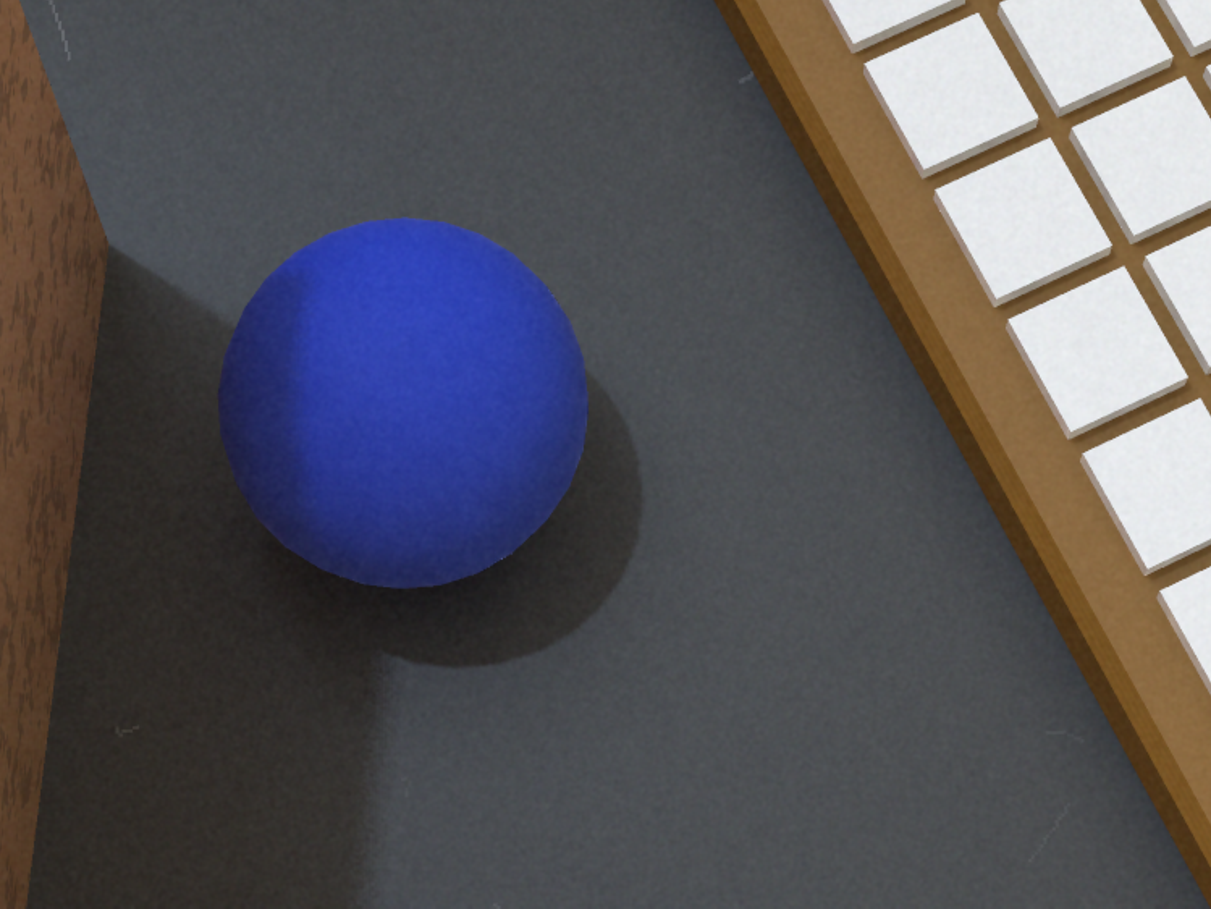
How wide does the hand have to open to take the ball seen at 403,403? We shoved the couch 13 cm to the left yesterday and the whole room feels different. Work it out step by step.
Depth ~ 41.5 cm
Opposite edges: (272, 532), (533, 272)
Span in pixels = sqrt((533 - 272)**2 + (532 - 272)**2) = 368 px
Focal length ~ 3560 px
True span = depth * span in pixels / focal length = 41.5 * 368 / 3560 = 4.3 cm
